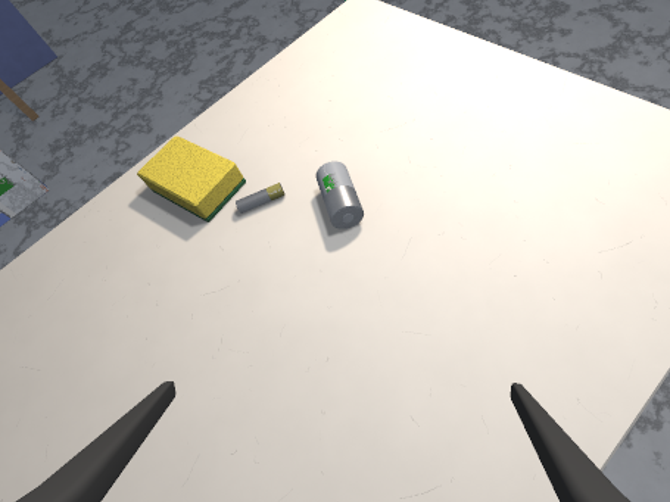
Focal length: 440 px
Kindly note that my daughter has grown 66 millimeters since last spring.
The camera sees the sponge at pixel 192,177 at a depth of 482 millimeters.
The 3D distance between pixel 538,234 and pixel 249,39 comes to 2159 millimeters.
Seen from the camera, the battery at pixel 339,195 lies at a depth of 420 millimeters.
